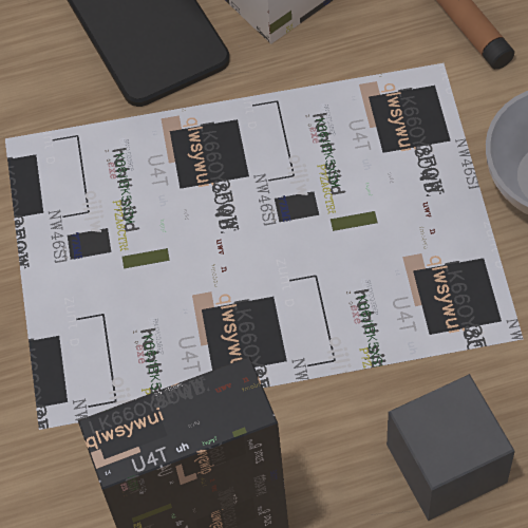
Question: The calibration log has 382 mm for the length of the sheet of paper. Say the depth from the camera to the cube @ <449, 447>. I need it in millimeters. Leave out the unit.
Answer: 1154

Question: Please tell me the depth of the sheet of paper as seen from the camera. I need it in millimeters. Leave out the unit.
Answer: 1318

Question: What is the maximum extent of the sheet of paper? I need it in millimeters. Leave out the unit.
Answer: 382

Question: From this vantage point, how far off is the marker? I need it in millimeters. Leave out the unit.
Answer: 1404

